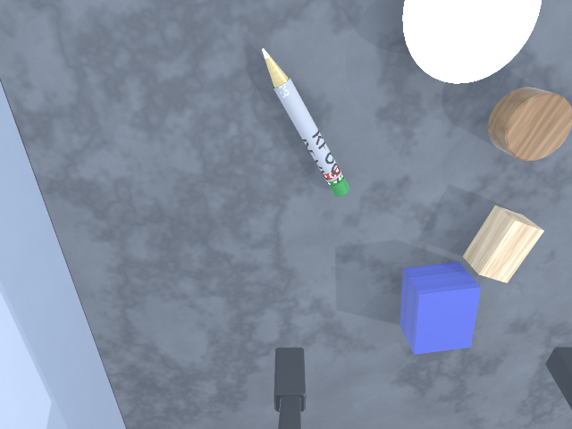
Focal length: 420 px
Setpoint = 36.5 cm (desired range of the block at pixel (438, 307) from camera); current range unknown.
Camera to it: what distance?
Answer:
38.1 cm
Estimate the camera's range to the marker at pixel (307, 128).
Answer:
32.4 cm
